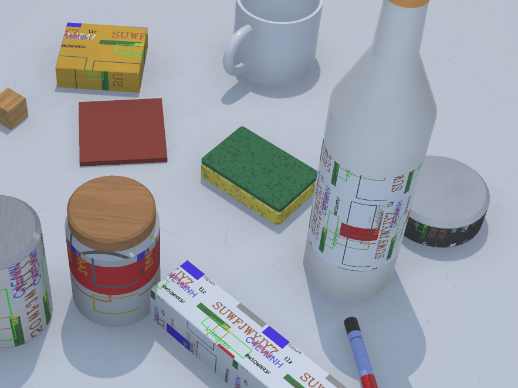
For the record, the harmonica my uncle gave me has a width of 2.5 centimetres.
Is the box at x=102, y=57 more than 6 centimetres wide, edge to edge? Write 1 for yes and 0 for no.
1

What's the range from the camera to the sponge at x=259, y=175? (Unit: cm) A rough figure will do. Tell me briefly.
Roughly 90 centimetres.

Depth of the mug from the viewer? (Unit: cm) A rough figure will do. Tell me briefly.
Approximately 98 centimetres.

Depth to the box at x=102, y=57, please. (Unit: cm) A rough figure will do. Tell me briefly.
Close to 101 centimetres.

